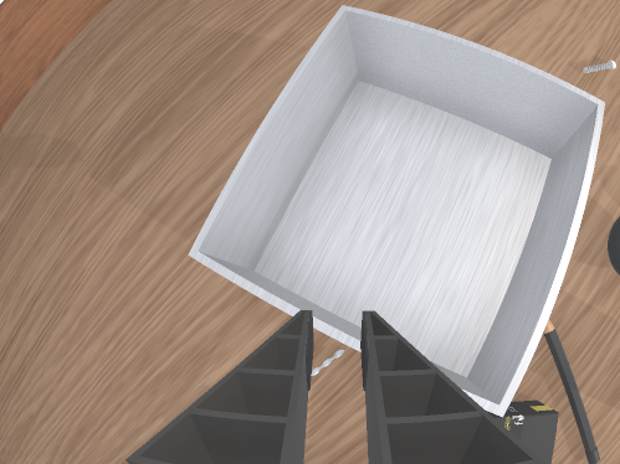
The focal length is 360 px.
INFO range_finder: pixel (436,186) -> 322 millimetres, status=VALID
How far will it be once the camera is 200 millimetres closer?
122 millimetres
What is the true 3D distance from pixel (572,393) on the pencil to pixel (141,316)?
442 millimetres
